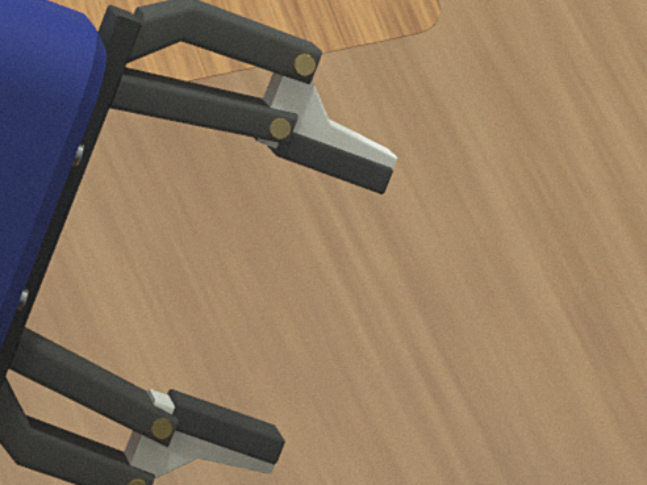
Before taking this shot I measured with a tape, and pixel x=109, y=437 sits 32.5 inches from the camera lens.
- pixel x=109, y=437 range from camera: 32.5 inches
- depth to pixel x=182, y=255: 33.7 inches
